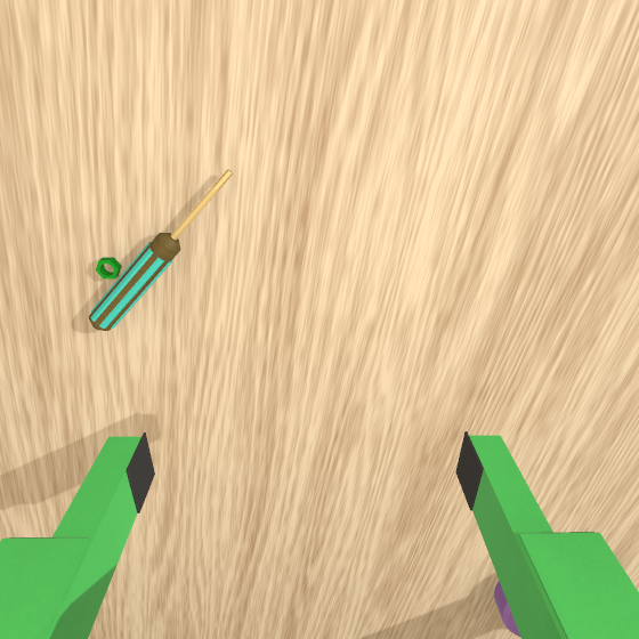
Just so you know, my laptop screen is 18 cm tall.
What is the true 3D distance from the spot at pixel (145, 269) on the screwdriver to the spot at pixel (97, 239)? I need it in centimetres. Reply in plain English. The distance from the spot at pixel (145, 269) on the screwdriver to the spot at pixel (97, 239) is 3 cm.
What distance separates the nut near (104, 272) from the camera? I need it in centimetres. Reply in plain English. The z-distance from the camera to the nut near (104, 272) is 22 cm.
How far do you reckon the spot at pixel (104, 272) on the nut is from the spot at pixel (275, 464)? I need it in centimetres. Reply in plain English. In the real scene, the spot at pixel (104, 272) on the nut and the spot at pixel (275, 464) are separated by 16 cm, point to point.
